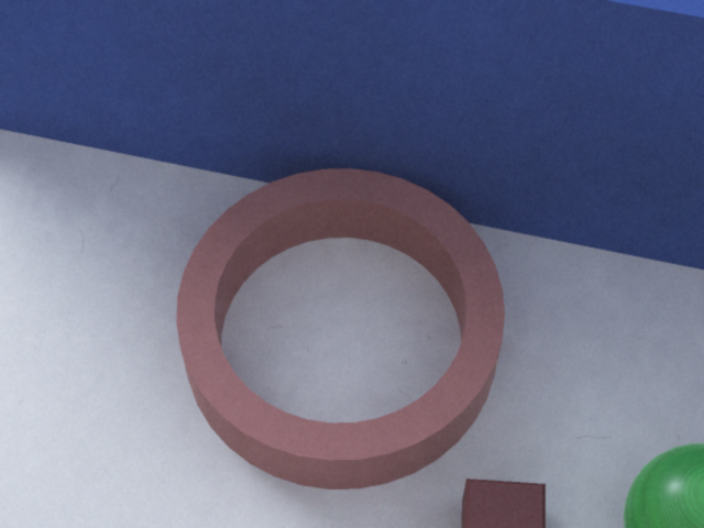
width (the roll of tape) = 3.8 inches
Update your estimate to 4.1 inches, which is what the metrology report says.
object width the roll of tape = 4.1 inches
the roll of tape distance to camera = 18.8 inches
